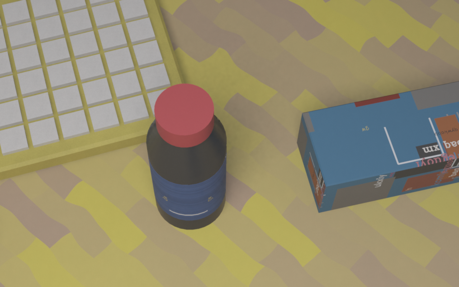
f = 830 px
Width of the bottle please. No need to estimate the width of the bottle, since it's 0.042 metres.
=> 0.042 metres
